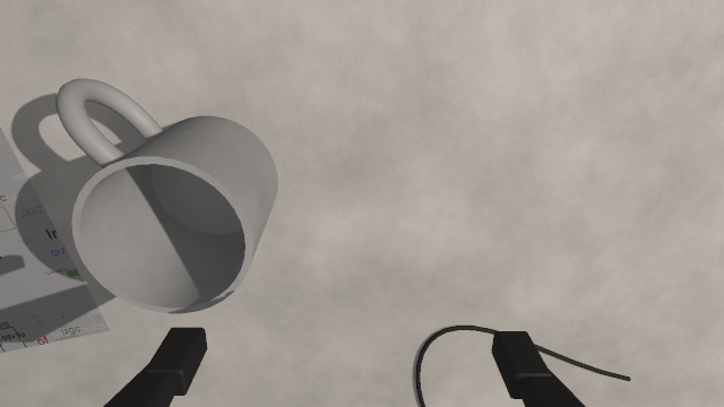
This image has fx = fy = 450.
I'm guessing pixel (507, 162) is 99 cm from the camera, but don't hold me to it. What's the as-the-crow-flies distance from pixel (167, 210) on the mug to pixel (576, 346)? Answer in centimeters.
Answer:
about 28.1 cm
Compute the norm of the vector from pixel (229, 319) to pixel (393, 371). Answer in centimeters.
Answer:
about 11.8 cm
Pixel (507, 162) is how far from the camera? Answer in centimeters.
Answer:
about 25.7 cm
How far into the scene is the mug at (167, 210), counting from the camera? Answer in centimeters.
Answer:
about 25.7 cm
